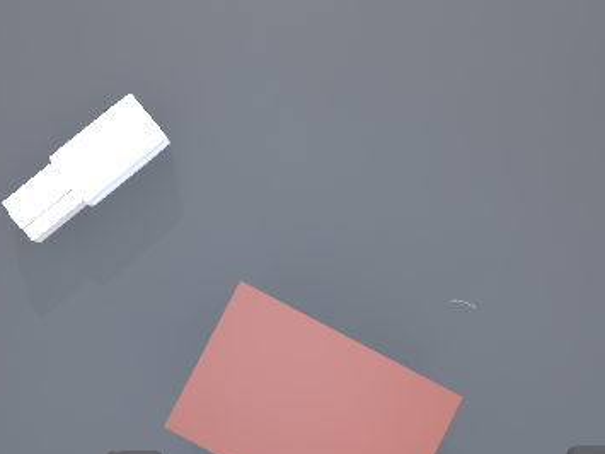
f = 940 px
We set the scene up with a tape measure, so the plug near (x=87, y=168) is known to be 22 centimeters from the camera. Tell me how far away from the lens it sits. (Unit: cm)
22 cm
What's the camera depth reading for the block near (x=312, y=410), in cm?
18.5 cm
